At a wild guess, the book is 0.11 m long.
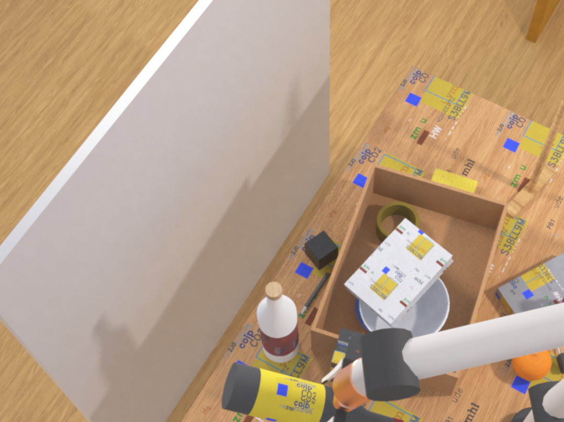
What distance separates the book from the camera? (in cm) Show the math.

Physical size ~ 18.9 cm
Edges: (367, 306), (429, 238)
Size in the image = sqrt((429 - 367)**2 + (306 - 238)**2) = 92 px
Focal length ~ 940 px
Depth = focal length * physical size / size in the image = 940 * 18.9 / 92 = 193.1 cm
